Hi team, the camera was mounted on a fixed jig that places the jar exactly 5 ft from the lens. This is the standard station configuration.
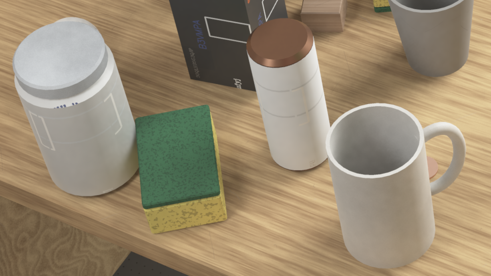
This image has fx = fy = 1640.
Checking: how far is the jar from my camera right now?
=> 5 ft
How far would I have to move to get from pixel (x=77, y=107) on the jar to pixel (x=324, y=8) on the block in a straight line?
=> 1 ft
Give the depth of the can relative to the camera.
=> 5 ft
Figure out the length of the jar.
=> 0.6 ft
